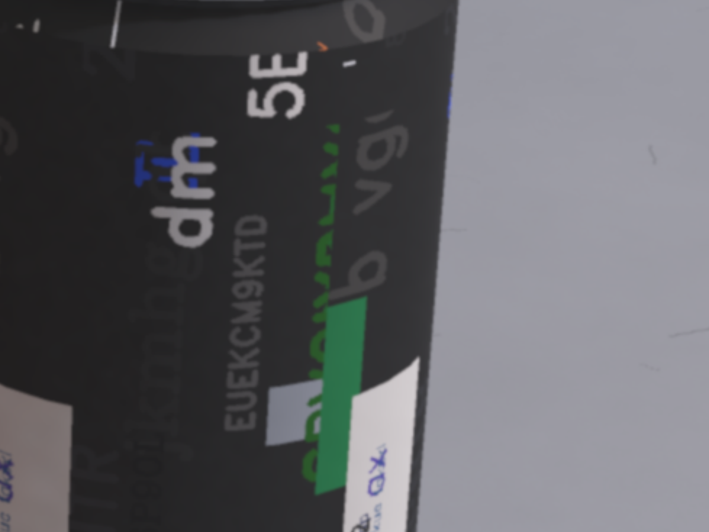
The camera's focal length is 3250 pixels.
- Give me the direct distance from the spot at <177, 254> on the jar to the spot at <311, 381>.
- ~30 mm
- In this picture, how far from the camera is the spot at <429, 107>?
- ~473 mm
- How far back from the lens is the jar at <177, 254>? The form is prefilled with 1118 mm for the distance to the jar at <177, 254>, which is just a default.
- ~457 mm
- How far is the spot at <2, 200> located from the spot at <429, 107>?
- ~63 mm
